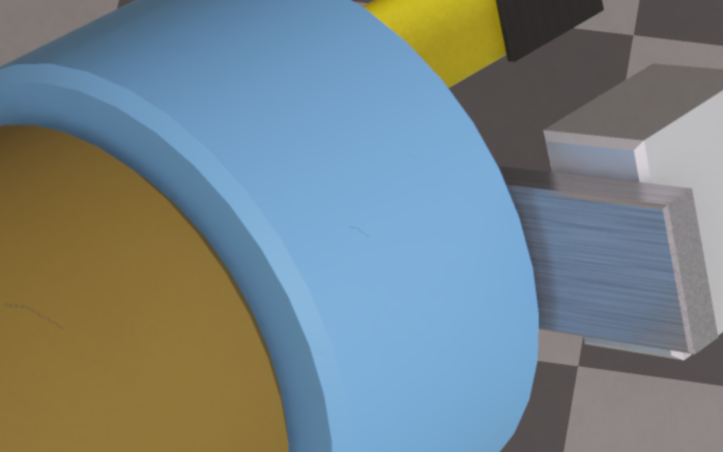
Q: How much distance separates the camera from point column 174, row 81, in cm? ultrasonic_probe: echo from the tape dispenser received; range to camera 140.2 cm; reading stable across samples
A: Close to 36 cm.
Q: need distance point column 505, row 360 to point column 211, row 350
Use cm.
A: Looks like 4.6 cm.
